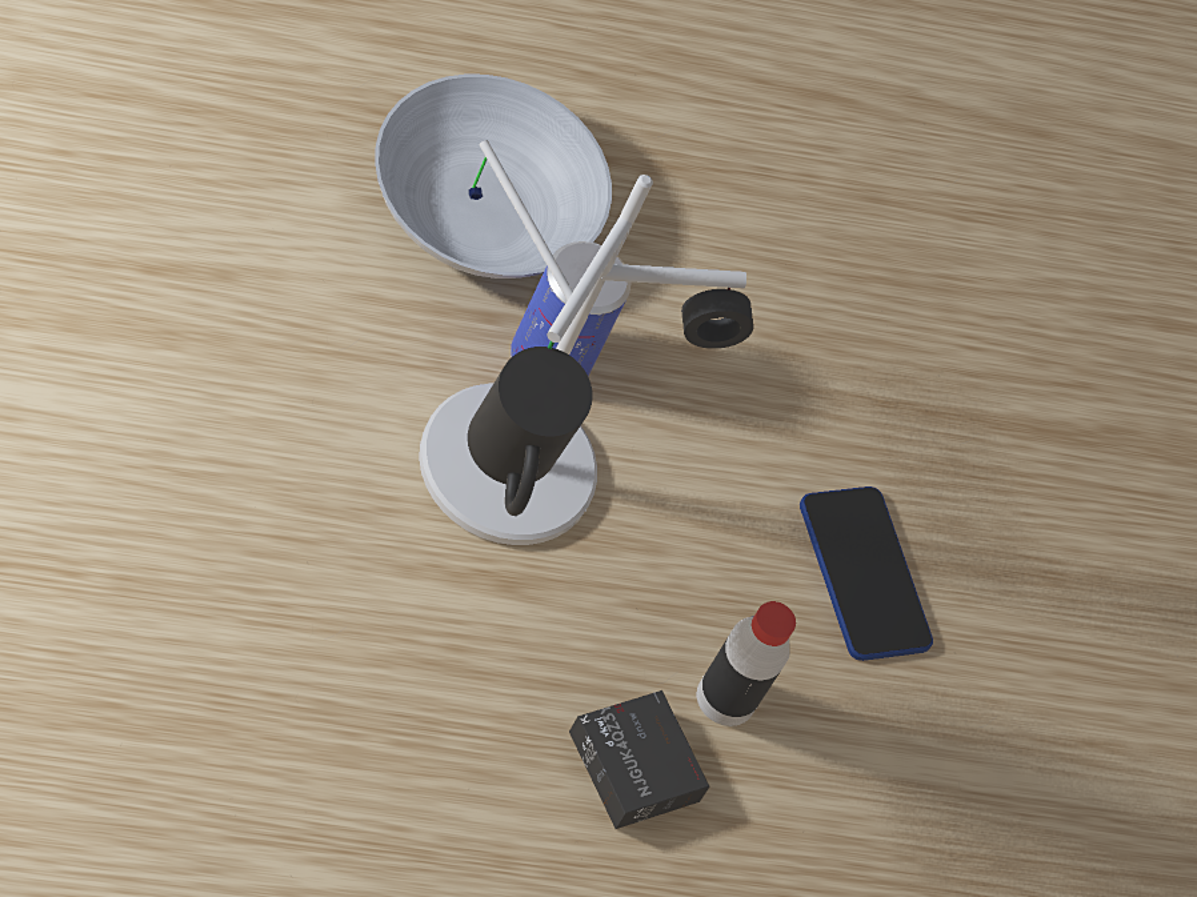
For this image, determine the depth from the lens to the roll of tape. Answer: The roll of tape sits about 2.69 m away.
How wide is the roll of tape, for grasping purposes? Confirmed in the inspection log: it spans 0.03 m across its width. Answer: Based on your figure, 0.03 m.
